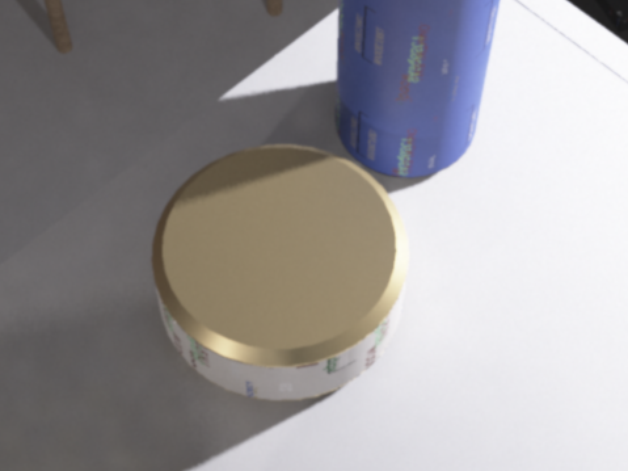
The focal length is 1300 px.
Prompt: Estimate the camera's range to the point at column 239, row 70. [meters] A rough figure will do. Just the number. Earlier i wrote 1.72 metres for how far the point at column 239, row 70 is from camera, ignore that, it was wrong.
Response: 2.29

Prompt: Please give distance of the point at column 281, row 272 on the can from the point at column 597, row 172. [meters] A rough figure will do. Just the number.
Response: 0.14

